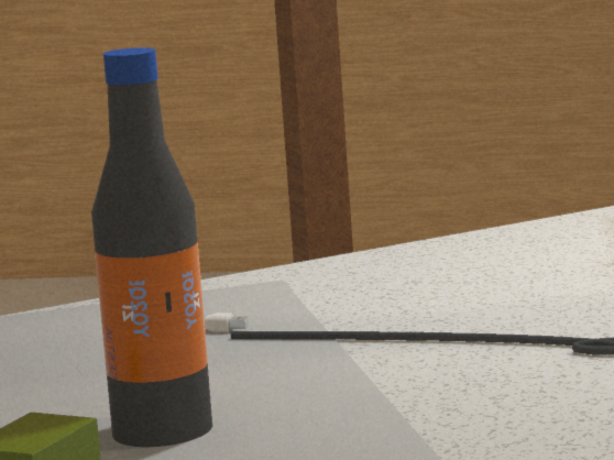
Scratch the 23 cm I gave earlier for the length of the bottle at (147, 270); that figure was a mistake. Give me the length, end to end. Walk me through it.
Depth ≈ 113.8 cm
Endpoints: (128, 48), (164, 445)
Apparent span = √((164 - 128)² + (445 - 48)²) = 399 px
Focal length ≈ 1960 px
Physical span = depth × apparent span / focal length = 113.8 × 399 / 1960 = 23.2 cm
